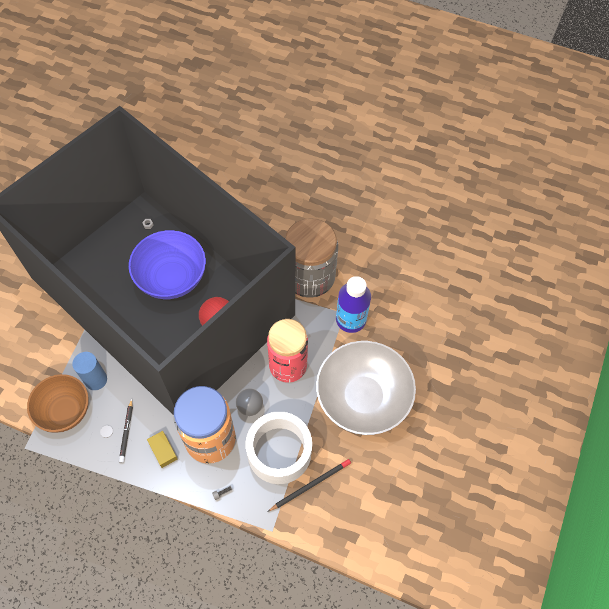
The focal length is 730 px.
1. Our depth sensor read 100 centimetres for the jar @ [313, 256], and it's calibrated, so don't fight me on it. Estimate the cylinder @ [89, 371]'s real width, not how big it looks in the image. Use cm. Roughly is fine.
3 centimetres wide.
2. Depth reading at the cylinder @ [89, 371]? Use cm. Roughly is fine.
96 centimetres.
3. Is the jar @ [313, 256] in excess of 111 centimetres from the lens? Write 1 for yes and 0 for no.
0
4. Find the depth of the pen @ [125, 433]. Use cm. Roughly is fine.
Depth: 99 centimetres.
